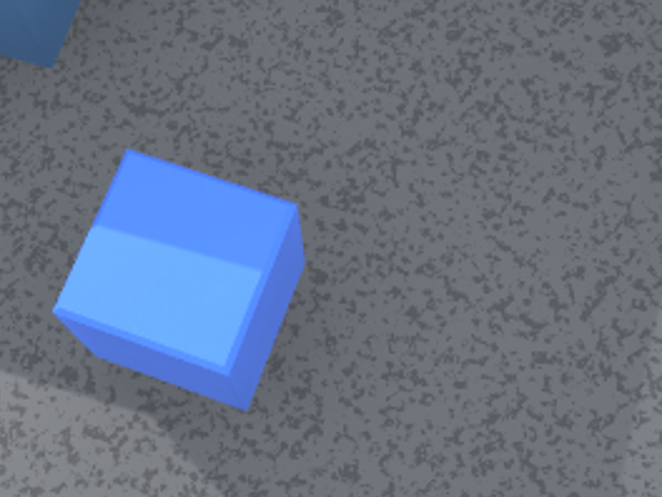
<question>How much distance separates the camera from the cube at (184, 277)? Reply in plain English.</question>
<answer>Relative to the camera, the cube at (184, 277) sits at a depth of 18 cm.</answer>
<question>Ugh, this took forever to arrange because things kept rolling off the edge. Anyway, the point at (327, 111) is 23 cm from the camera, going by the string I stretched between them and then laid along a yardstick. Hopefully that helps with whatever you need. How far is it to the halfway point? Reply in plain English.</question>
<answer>That comes to 11.5 cm.</answer>
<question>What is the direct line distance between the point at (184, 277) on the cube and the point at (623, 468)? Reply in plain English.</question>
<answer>The vector from the point at (184, 277) on the cube to the point at (623, 468) has a length of 9.6 cm.</answer>
